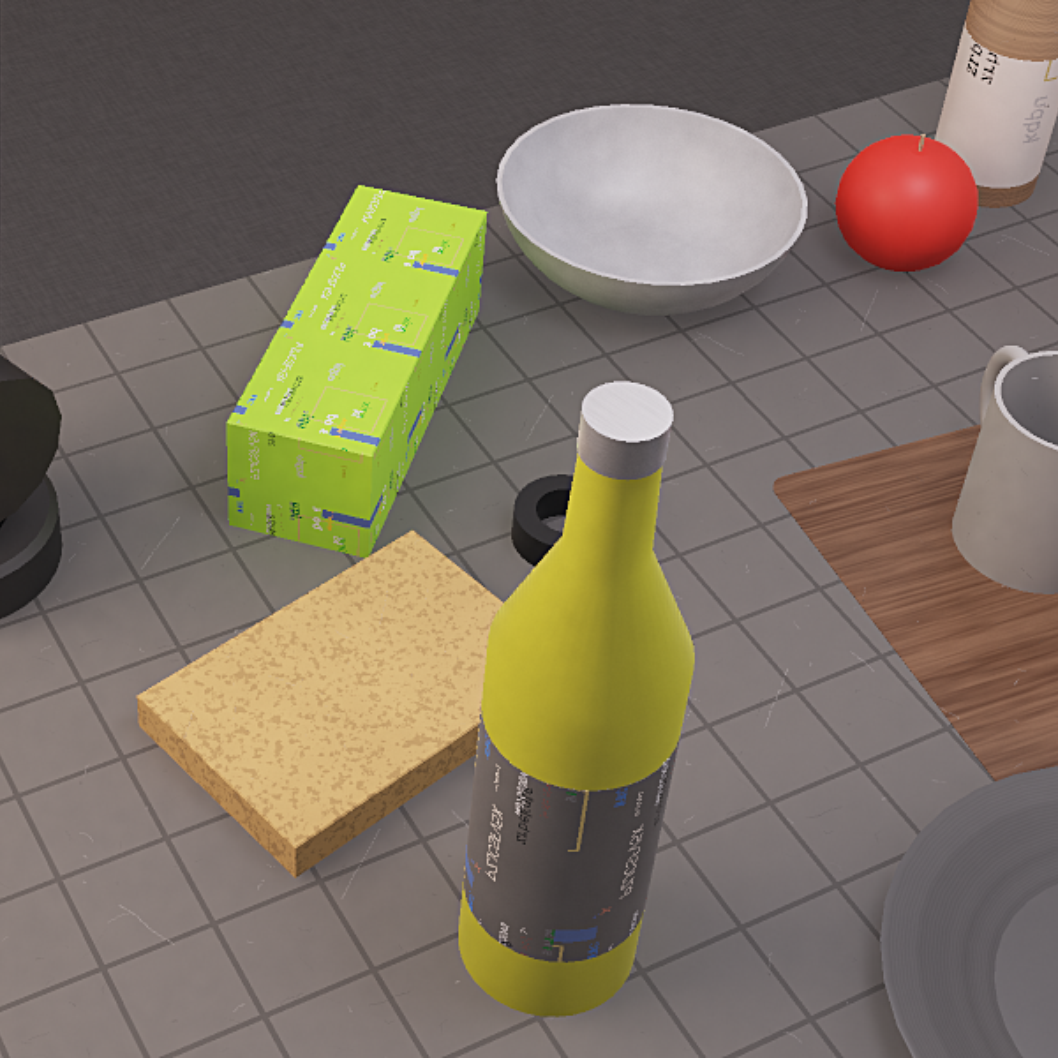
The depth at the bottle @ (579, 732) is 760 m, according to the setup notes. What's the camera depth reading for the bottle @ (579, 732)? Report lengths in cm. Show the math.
760 m can't be right, so I'll go by the picture.
Physical size ≈ 7.4 cm
Endpoints: (485, 679), (684, 718)
Size in pixels = √((684 - 485)² + (718 - 679)²) = 203 px
Focal length ≈ 2090 px
Distance from the camera = focal length × physical size / size in pixels = 2090 × 7.4 / 203 = 76.2 cm
